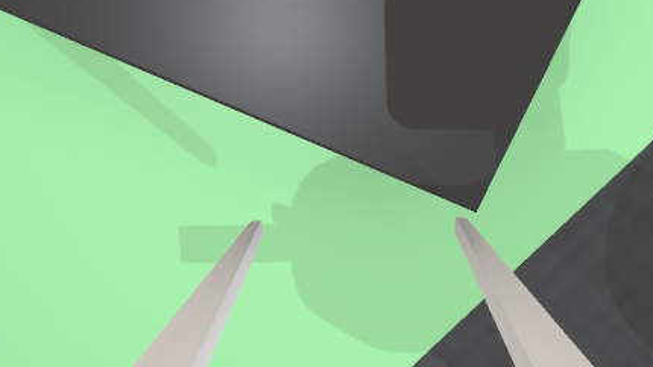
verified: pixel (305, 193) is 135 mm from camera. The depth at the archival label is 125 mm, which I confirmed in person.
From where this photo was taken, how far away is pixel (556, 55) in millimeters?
124 mm
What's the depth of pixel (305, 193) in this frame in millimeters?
135 mm
